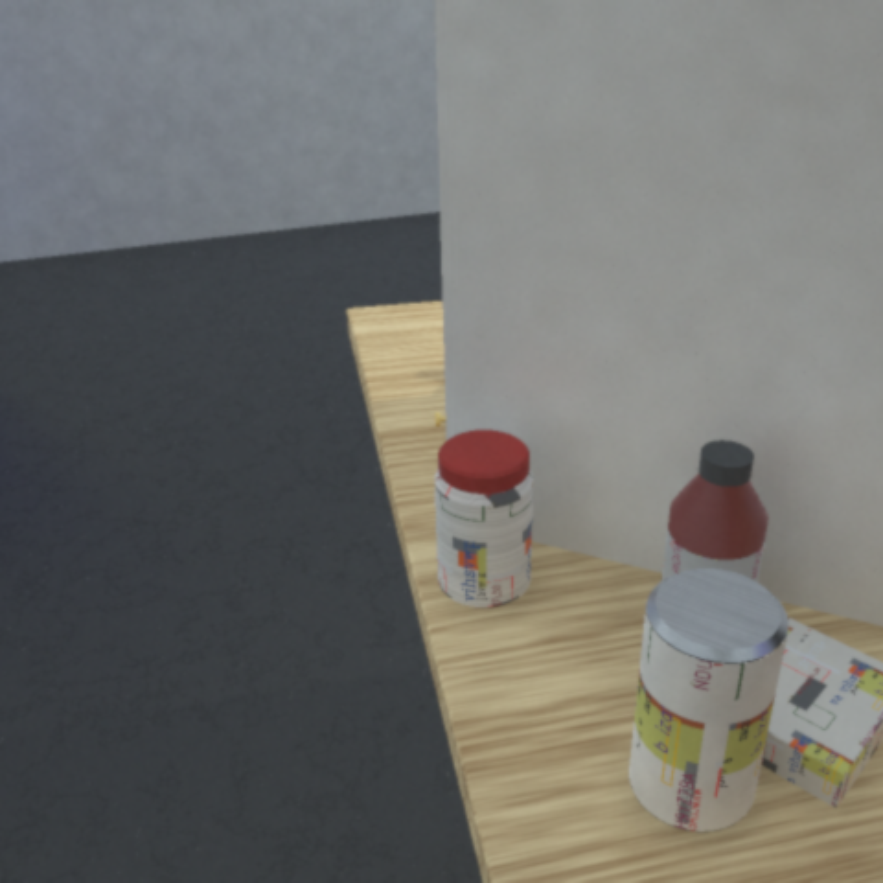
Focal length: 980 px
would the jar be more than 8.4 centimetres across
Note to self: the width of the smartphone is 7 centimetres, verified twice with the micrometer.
no

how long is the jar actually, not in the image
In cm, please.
about 11.4 centimetres

